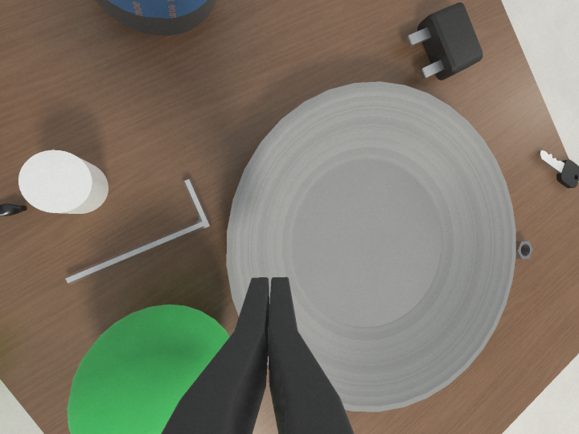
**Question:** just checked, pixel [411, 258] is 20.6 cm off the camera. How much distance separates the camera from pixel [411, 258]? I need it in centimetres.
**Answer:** 20.6 cm.

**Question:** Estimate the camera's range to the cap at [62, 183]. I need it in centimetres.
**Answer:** 13.2 cm.

